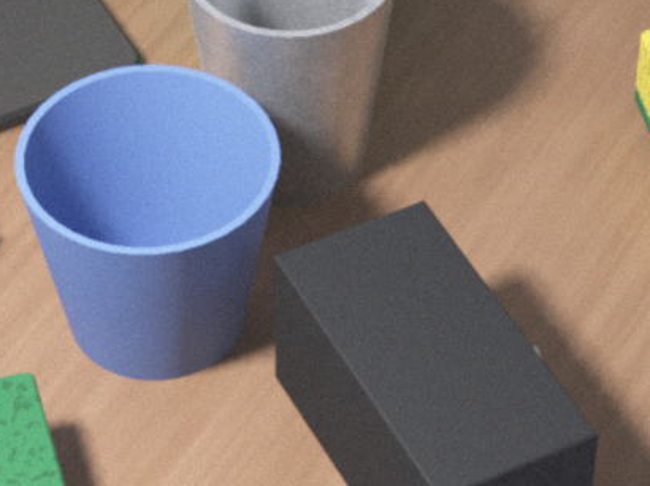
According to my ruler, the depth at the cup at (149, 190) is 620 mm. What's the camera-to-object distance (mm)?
620 mm

